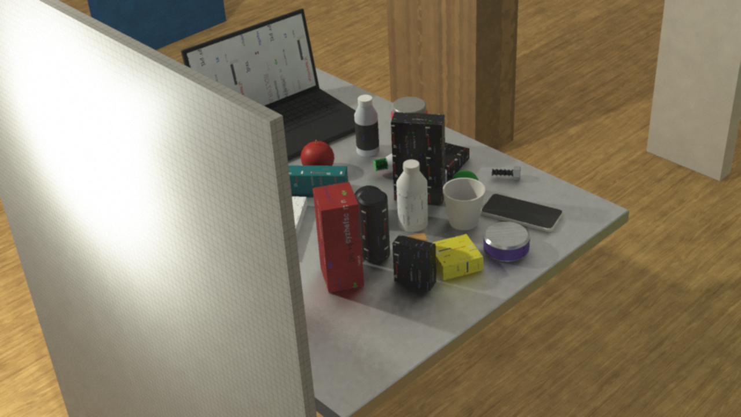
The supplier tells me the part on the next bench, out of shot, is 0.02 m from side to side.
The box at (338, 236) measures 0.07 m across.
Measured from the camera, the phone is 1.98 m away.
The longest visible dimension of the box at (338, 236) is 0.19 m.
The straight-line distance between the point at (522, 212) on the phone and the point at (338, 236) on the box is 0.41 m.
